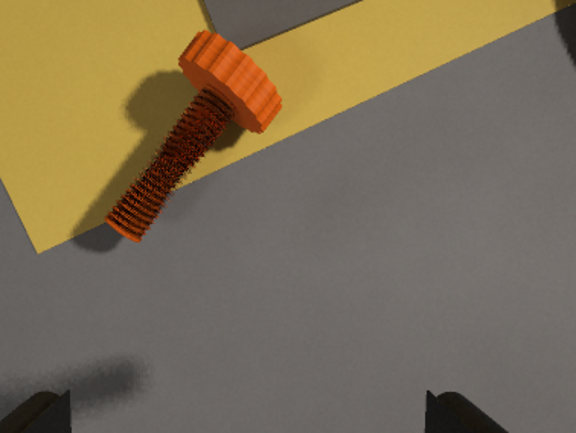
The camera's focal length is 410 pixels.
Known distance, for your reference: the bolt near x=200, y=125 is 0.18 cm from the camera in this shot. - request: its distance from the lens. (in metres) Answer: 0.18 cm can't be right. It looks like about 0.18 m.
